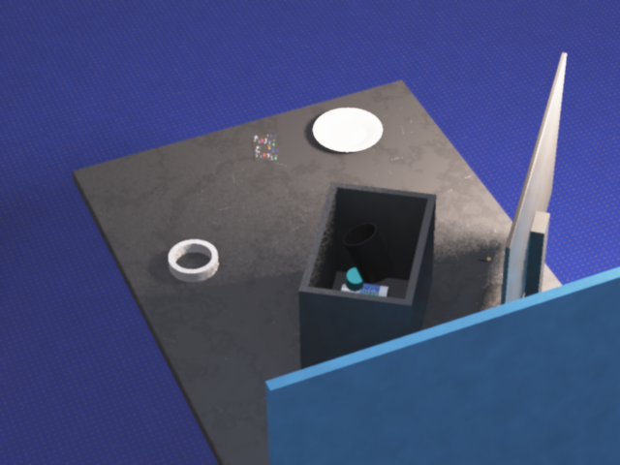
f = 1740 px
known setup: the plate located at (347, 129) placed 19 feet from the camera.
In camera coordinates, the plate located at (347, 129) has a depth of 19 feet.
